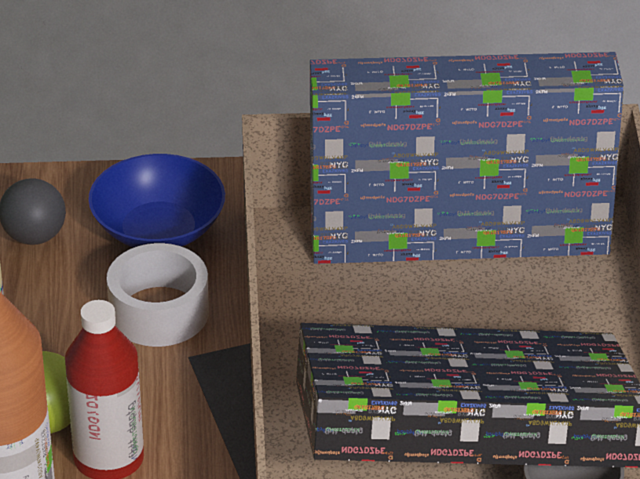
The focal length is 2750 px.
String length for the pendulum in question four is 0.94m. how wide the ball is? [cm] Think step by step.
Depth ≈ 273.9 cm
Edge pixels: (8, 187), (56, 235)
Size in the image = √((56 − 8)² + (235 − 187)²) = 68 px
True size = depth × size in the image ÷ focal length = 273.9 × 68 ÷ 2750 = 6.8 cm
